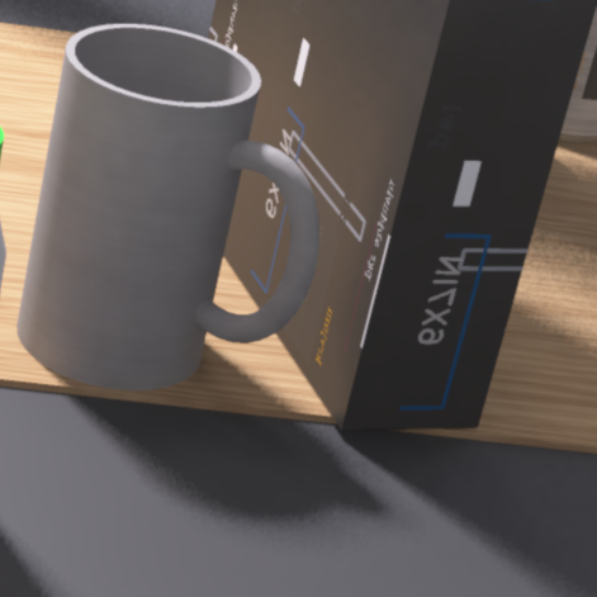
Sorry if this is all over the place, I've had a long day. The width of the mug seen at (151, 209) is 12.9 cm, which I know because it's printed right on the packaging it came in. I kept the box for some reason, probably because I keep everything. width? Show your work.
True size = 12.9 cm (as stated)
So the width is 12.9 cm.
